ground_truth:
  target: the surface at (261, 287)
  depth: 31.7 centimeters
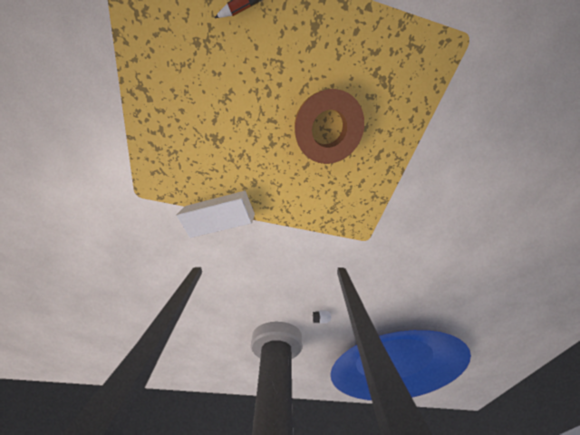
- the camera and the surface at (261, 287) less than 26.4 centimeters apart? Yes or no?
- No
